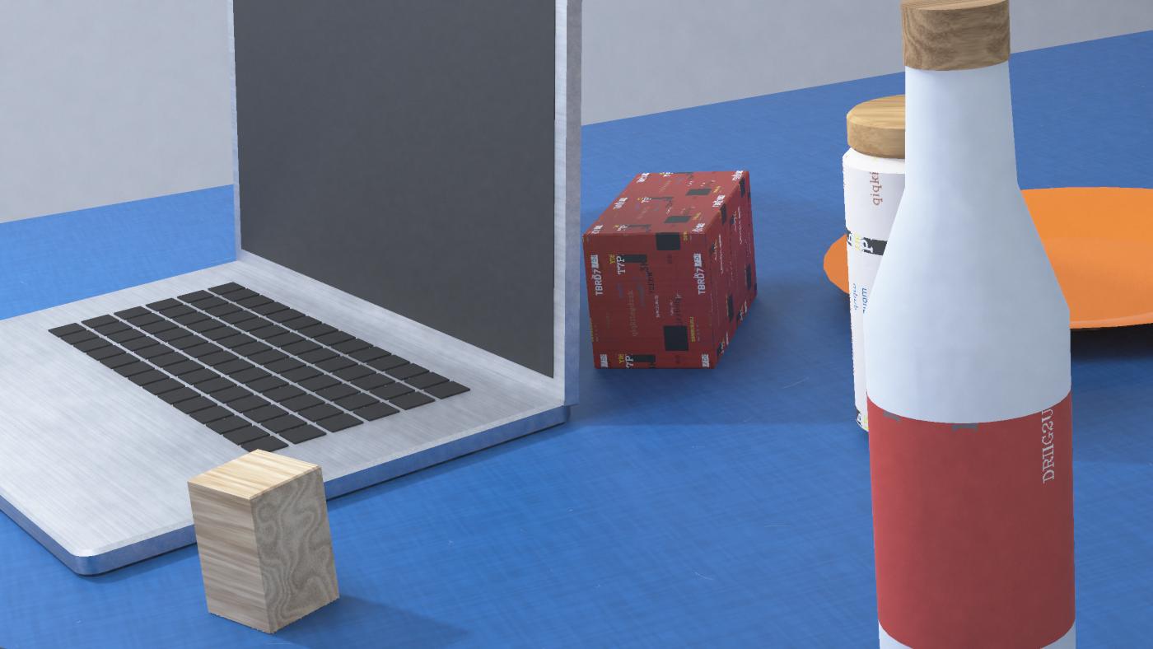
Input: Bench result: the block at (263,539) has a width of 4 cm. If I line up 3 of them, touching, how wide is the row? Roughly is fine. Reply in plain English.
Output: That comes to 12 cm.
